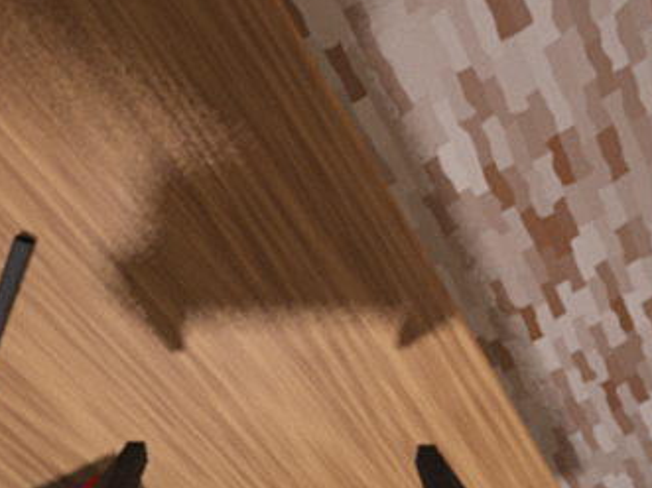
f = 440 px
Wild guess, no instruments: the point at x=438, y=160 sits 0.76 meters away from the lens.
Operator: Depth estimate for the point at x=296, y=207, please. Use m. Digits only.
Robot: 0.148
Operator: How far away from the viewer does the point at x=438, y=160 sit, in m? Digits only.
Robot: 0.92
